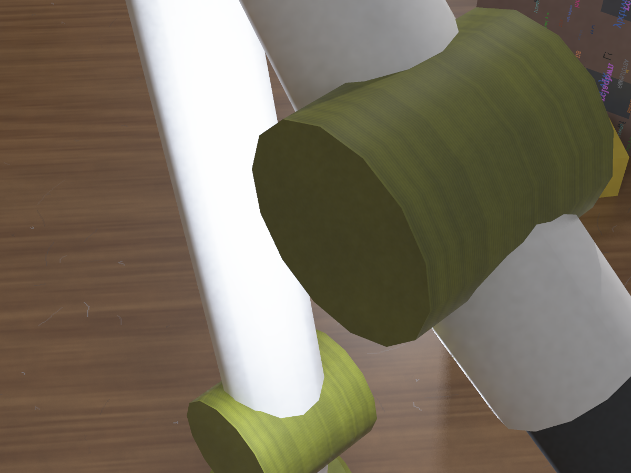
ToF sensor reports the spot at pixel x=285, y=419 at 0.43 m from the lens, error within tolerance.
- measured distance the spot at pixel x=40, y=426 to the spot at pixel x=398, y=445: 0.163 m
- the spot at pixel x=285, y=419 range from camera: 0.43 m
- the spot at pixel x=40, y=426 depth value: 0.546 m
